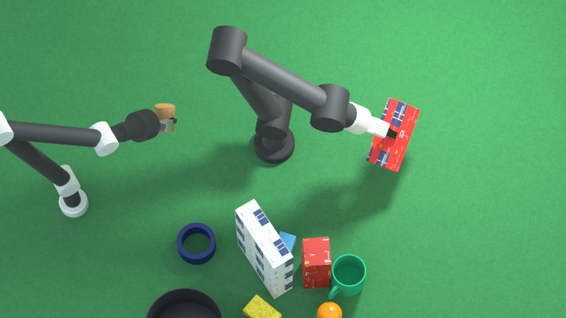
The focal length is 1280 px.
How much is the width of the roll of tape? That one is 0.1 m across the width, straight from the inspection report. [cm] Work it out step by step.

True size = 10.0 cm, as given
So the width is 10.0 cm.
